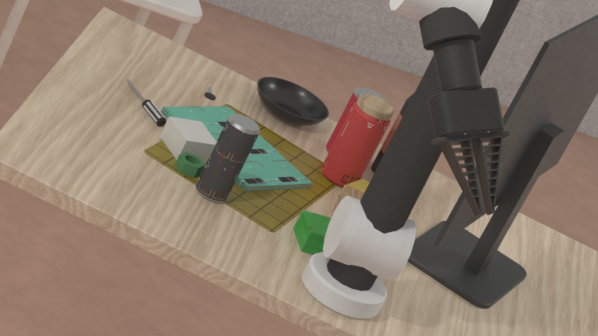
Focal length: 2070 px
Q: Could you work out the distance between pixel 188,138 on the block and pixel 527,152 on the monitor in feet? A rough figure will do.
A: About 2 ft
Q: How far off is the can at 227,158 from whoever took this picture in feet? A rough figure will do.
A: About 10 ft
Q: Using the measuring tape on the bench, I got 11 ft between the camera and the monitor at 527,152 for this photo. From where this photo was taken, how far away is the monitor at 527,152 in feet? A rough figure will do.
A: 11 ft
